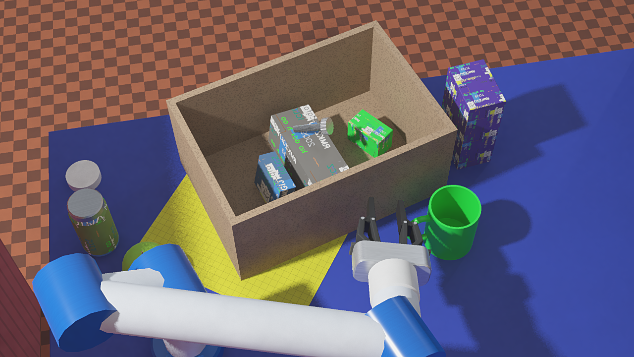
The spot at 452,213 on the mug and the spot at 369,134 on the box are 20cm apart.
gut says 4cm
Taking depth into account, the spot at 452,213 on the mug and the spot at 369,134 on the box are 20cm apart.
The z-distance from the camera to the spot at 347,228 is 144cm.
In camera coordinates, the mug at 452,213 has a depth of 145cm.
